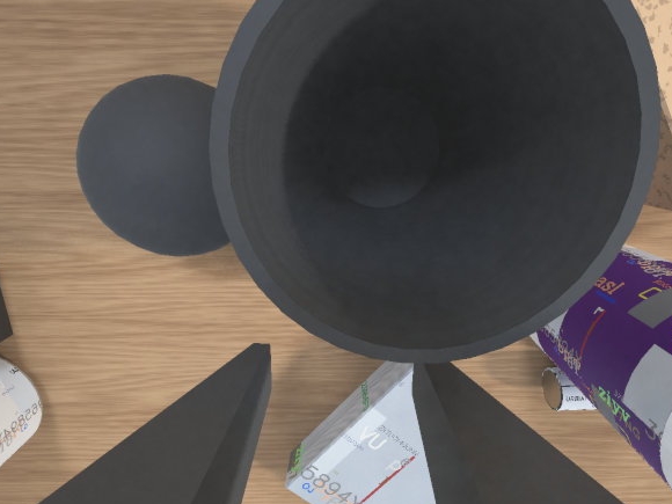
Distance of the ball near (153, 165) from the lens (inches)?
4.1
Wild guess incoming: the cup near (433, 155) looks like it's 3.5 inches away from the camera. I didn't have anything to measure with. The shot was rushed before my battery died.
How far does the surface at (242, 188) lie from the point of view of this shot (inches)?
2.8
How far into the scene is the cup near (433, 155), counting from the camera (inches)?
6
